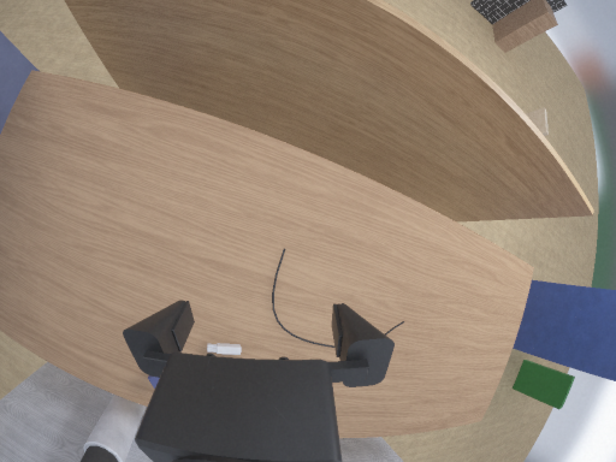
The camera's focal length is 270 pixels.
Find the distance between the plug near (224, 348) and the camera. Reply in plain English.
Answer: 38.1 cm.
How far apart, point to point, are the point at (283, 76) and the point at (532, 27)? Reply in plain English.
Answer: About 252.3 cm, straight-line.
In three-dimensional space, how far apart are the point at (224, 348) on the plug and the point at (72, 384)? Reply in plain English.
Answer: Roughly 78.7 cm.
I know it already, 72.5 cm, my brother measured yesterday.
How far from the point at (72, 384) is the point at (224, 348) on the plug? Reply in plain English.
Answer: Based on your figure, 72.5 cm.
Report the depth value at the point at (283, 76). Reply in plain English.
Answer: Depth: 45.8 cm.
